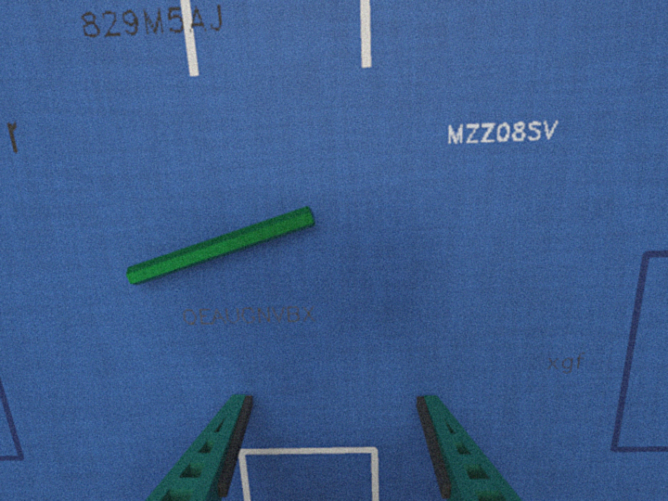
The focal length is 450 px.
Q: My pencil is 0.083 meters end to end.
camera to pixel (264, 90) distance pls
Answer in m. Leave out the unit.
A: 0.117
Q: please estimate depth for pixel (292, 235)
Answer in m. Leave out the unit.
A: 0.128
